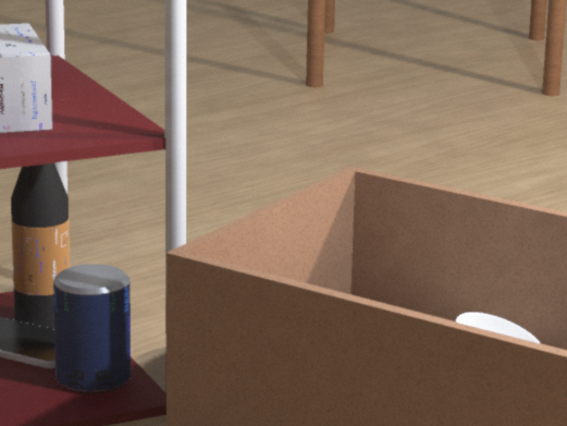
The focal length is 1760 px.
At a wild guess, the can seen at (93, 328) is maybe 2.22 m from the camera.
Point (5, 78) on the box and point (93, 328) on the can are 0.26 m apart.
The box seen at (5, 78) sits 1.6 m from the camera.
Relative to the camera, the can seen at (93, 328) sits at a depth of 1.69 m.
